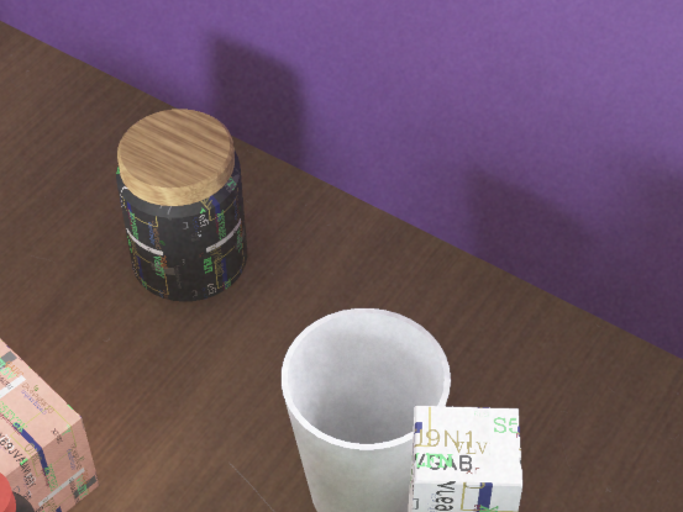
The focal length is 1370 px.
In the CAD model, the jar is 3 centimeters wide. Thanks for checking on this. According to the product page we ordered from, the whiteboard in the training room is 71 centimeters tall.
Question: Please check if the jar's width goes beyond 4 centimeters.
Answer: Nope

